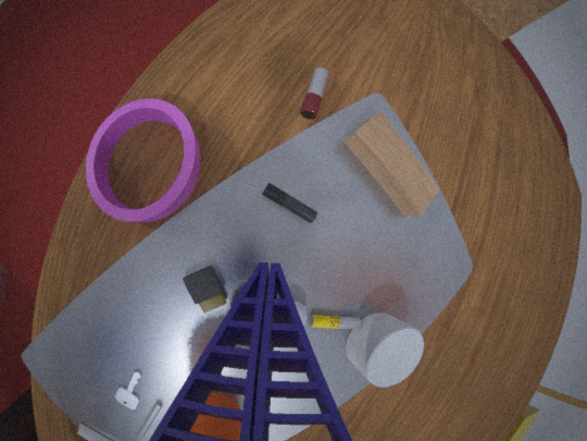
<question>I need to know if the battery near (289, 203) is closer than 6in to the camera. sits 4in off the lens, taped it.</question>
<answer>yes</answer>
